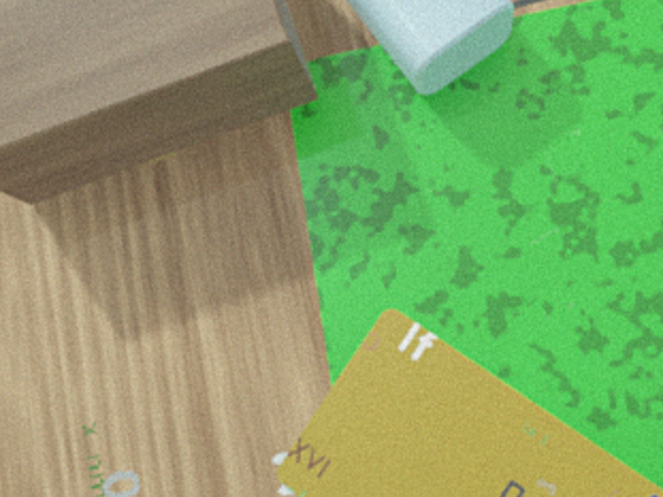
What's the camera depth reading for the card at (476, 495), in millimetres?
185 millimetres
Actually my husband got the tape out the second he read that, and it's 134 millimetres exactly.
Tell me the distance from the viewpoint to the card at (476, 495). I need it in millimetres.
134 millimetres
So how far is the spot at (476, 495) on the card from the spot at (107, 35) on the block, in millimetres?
107 millimetres
